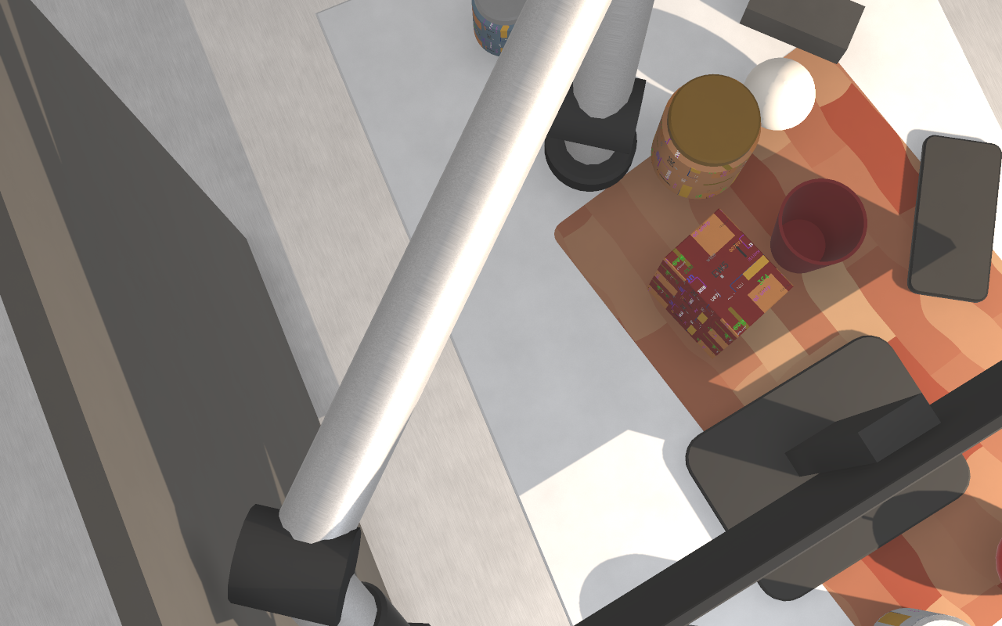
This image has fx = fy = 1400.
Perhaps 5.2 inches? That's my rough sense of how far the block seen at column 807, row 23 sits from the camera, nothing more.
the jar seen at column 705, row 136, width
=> Around 3.3 inches.
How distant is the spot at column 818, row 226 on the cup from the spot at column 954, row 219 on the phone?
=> Around 5 inches.
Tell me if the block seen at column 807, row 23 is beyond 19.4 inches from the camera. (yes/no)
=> Yes.
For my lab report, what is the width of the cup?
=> Around 3.3 inches.
